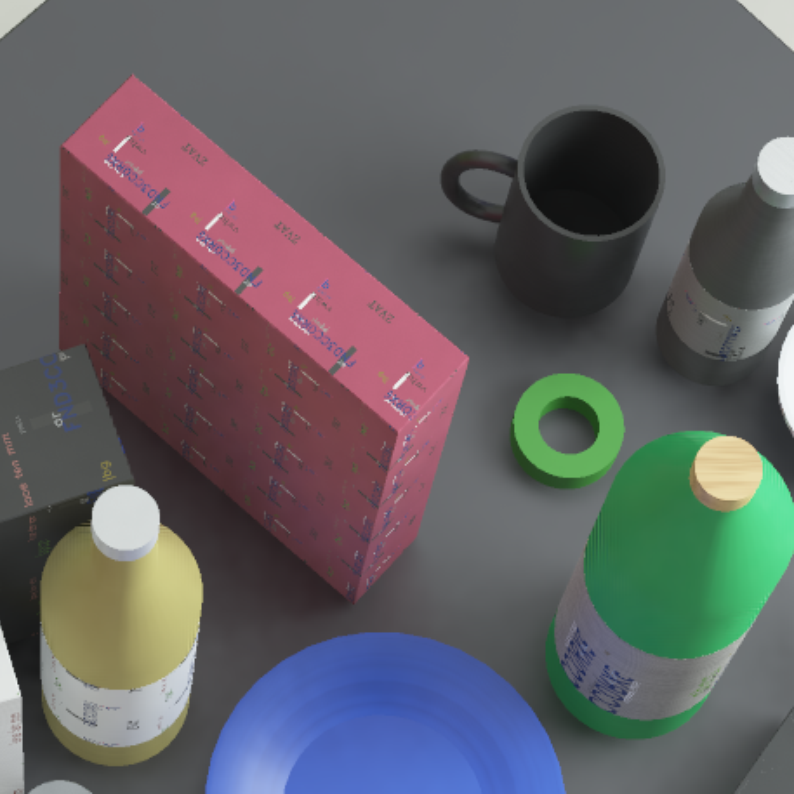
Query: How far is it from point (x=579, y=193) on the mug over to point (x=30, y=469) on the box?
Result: ~0.42 meters.
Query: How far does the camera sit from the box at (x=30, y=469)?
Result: ~1.8 meters.
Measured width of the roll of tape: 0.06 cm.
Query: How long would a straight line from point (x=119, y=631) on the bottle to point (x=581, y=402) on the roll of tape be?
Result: ~0.36 meters.
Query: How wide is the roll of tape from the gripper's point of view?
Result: 0.06 cm can't be right. It looks like about 0.06 meters.
